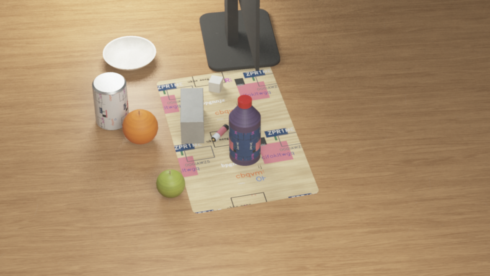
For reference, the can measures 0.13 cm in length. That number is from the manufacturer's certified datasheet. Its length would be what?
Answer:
That 0.13 cm doesn't fit this picture. I'd estimate 0.13 m.
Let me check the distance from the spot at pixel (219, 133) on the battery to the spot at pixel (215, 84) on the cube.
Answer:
0.15 m
